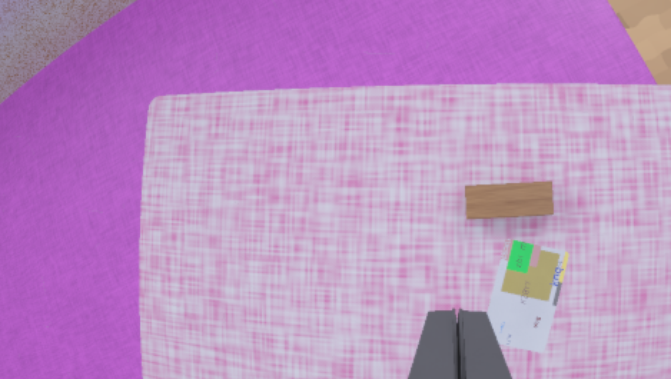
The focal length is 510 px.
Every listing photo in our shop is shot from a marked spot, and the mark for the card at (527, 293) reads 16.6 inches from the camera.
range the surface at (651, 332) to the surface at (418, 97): 12.2 inches
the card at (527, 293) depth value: 16.6 inches
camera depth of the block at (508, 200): 16.3 inches
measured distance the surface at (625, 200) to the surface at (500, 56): 7 inches
